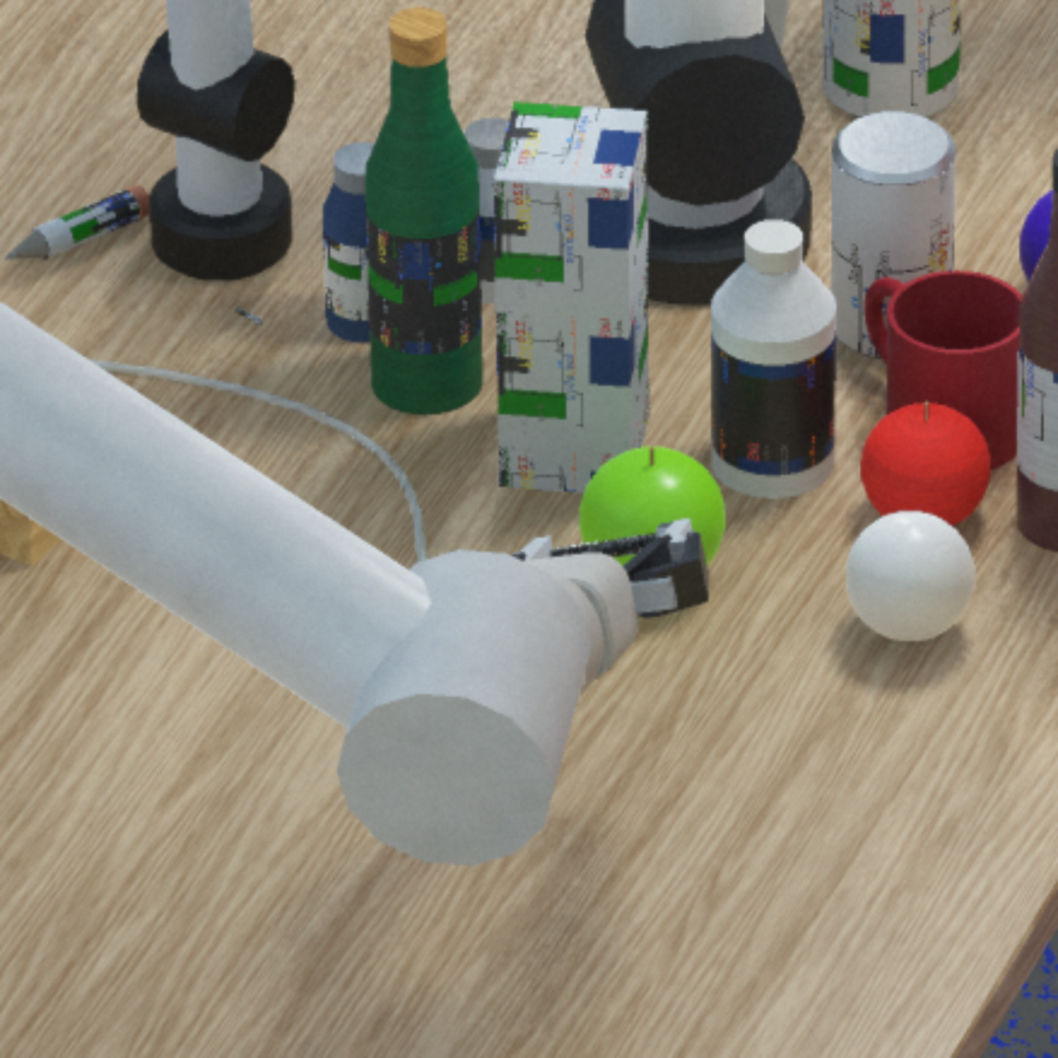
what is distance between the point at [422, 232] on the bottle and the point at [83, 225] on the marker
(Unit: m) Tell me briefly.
Looks like 0.27 m.
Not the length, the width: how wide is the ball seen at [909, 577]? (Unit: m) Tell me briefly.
Roughly 0.06 m.
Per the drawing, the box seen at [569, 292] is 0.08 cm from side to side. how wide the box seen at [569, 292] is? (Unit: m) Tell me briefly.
Roughly 0.08 m. The 0.08 cm figure must have the wrong number or unit.
